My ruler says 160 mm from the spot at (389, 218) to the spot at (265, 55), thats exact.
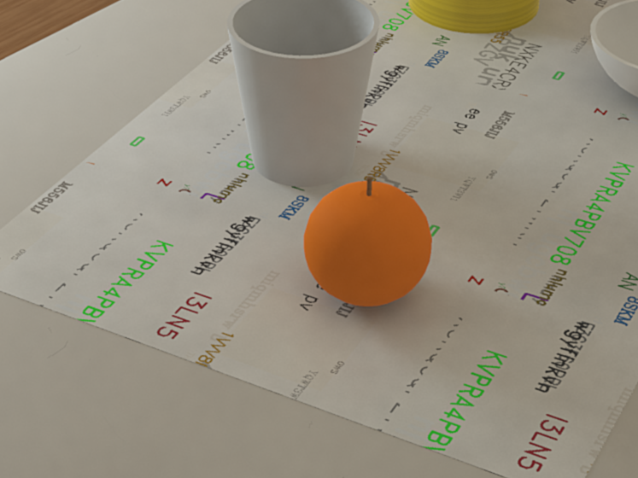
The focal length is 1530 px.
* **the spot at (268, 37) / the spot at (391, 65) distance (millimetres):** 166
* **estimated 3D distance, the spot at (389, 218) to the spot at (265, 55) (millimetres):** 160
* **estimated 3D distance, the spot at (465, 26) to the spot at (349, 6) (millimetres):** 218
